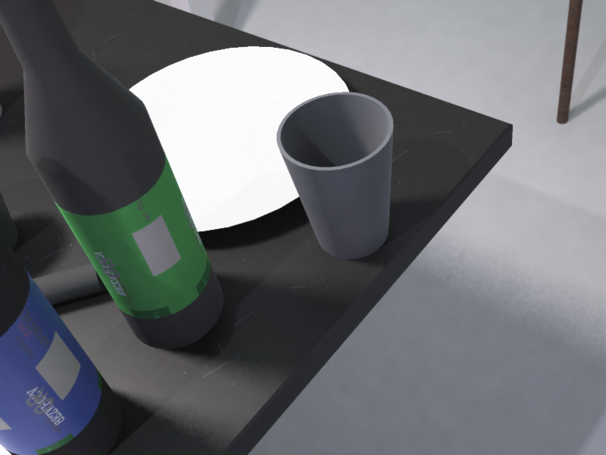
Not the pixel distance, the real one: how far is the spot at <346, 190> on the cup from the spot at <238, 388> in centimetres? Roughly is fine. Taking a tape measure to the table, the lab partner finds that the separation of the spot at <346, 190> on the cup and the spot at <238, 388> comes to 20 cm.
20
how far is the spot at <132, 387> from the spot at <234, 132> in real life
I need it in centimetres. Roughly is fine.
35
